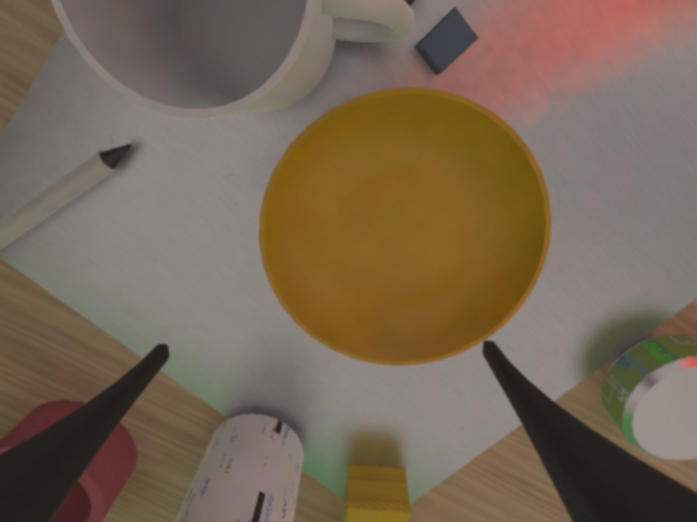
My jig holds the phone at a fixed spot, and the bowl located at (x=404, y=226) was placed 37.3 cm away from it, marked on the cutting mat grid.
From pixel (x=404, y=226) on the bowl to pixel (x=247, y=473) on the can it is 26.3 cm.
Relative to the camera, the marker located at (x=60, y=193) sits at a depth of 35.8 cm.
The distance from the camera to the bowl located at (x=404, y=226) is 37.3 cm.
